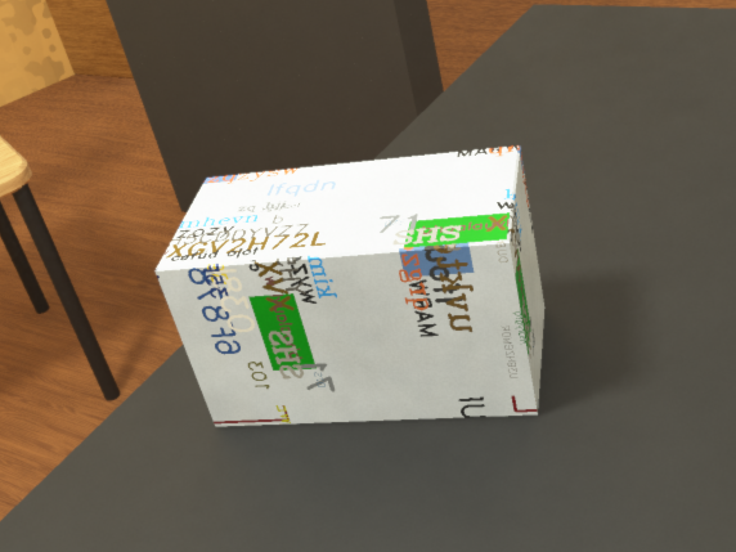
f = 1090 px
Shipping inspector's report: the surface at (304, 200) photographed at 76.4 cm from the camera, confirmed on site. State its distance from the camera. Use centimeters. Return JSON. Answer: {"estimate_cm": 76.4}
